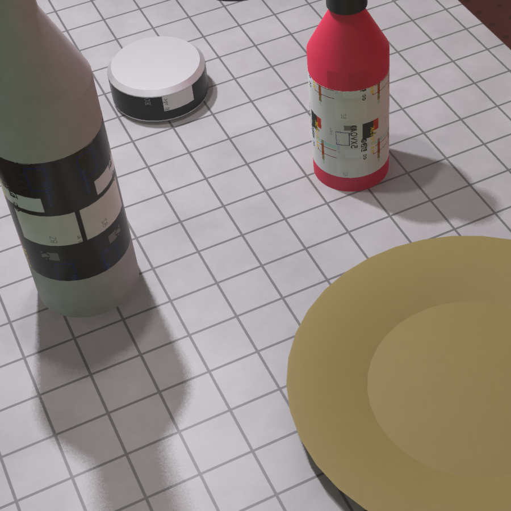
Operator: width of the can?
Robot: 8.3 centimetres
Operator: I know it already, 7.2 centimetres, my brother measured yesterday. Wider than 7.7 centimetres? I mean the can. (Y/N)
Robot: N
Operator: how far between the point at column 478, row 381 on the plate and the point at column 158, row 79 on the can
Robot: 34 centimetres
